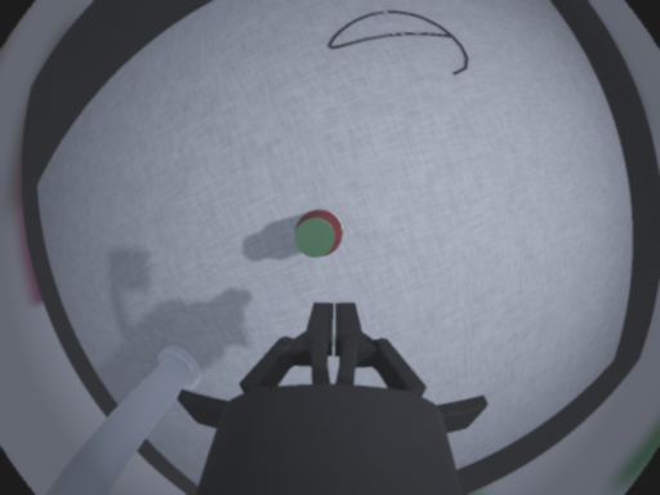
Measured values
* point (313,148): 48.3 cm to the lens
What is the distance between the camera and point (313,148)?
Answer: 48.3 cm
